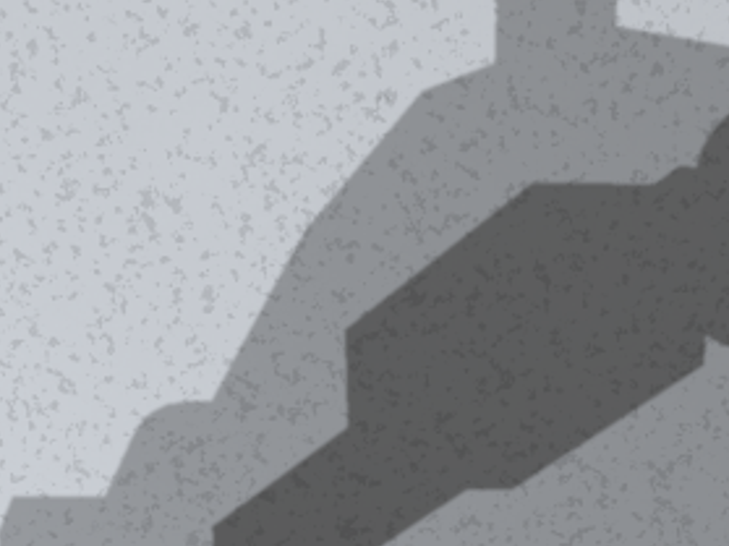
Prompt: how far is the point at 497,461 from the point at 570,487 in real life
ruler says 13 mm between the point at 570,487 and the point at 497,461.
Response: The distance from the point at 570,487 to the point at 497,461 is 13 mm.

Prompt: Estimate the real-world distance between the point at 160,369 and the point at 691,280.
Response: Straight-line distance, the point at 160,369 to the point at 691,280: 83 mm.

